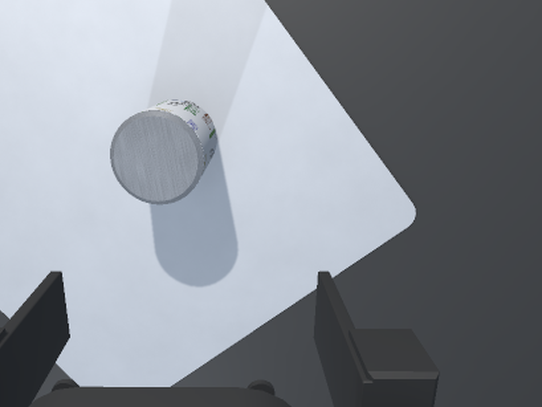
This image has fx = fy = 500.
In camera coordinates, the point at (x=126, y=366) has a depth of 558 mm.
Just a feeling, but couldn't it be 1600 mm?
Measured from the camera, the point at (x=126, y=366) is 558 mm away.
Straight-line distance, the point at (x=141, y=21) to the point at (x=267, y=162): 173 mm.
